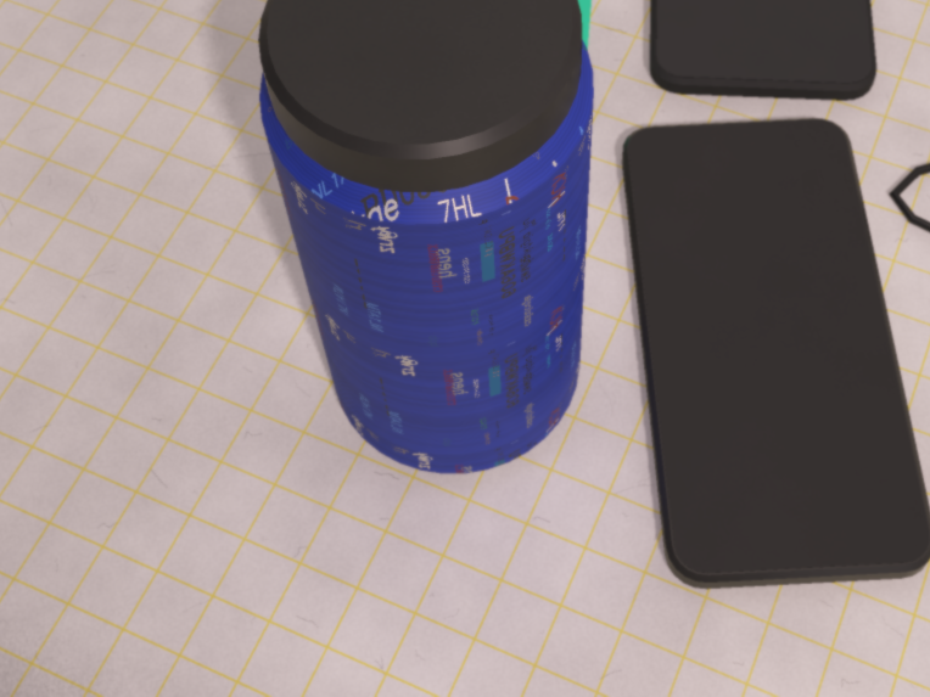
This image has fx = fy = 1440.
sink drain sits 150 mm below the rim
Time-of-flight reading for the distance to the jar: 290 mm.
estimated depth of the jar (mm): 290
